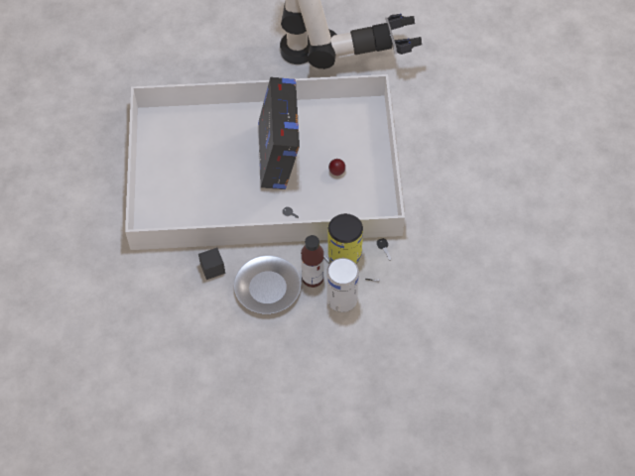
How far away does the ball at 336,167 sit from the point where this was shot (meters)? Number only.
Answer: 2.5
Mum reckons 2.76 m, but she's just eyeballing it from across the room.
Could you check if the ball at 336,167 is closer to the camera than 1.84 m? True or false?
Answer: False.
